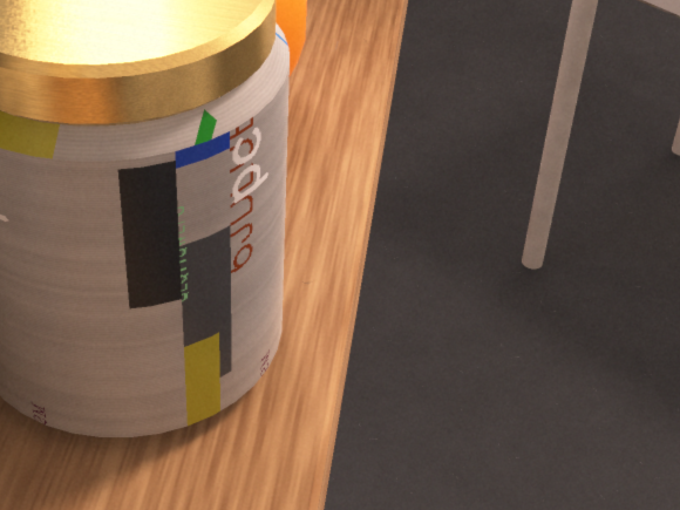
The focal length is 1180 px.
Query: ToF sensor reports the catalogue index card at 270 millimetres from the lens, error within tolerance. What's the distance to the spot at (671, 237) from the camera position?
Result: 1663 millimetres
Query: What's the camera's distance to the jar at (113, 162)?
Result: 243 millimetres
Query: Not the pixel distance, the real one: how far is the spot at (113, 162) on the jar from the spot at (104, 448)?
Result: 92 millimetres
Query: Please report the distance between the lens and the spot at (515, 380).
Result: 1440 millimetres
